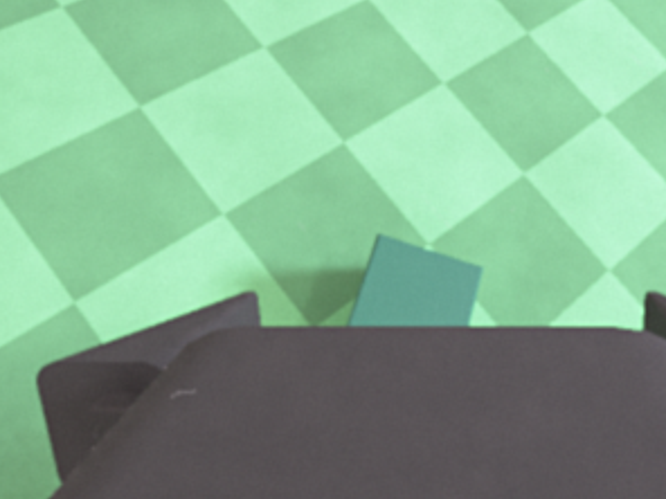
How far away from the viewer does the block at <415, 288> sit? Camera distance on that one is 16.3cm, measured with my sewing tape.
16.3cm

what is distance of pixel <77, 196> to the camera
19.9cm

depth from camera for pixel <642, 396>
6cm

